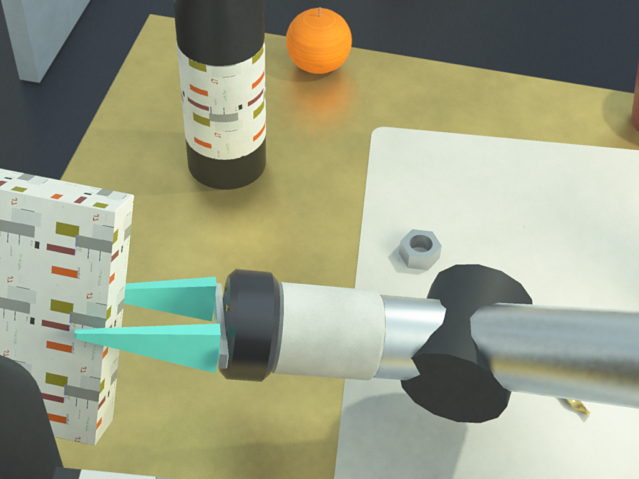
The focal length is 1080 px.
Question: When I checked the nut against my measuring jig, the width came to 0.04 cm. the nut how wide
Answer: It looks closer to 0.04 m, so I'd double-check that 0.04 cm.

